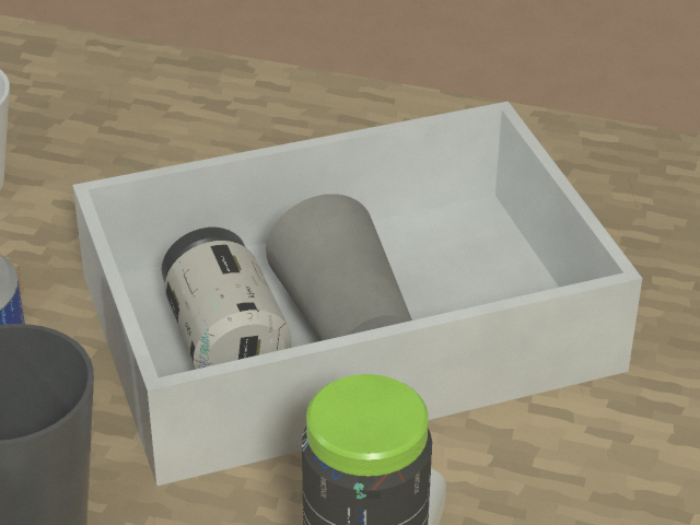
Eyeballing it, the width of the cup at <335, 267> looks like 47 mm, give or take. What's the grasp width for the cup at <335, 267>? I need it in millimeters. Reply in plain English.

In reality, the cup at <335, 267> is 65 mm wide.

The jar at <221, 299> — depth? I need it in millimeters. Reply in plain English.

The distance between the lens and the jar at <221, 299> is 976 mm.

